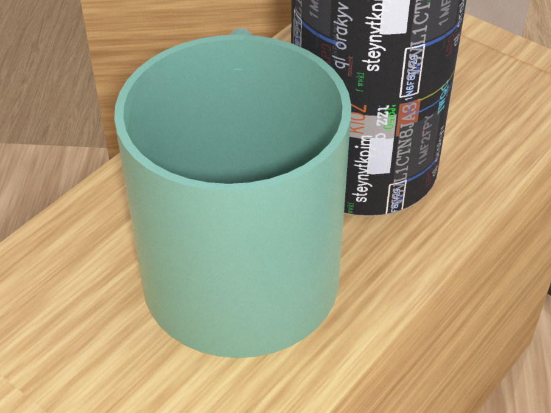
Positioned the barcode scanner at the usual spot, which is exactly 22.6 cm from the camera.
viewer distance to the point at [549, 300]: 65 cm.
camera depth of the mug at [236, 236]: 31.4 cm.
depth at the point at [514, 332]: 56.4 cm.
